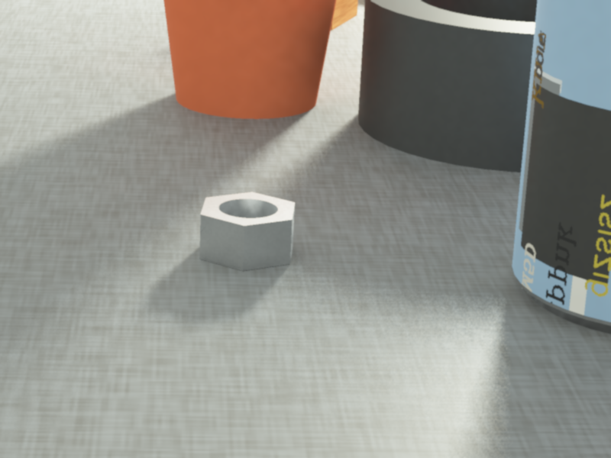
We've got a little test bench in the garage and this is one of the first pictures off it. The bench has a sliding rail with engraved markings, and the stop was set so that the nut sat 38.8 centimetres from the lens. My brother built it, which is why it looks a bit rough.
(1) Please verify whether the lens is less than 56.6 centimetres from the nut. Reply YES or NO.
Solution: YES
